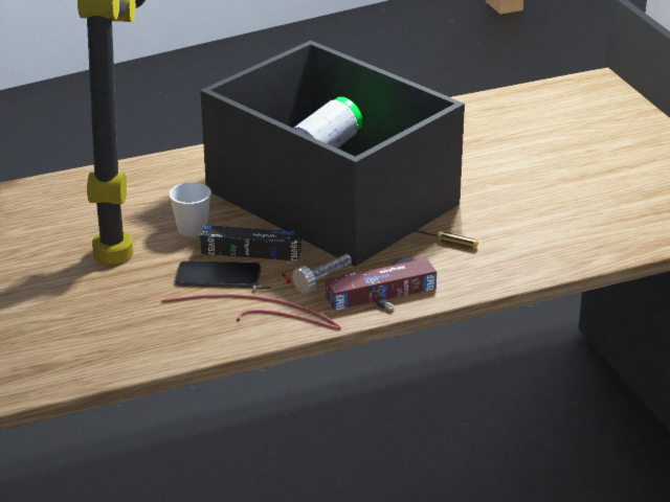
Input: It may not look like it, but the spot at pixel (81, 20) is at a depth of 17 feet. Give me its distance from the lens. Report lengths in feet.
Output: 17
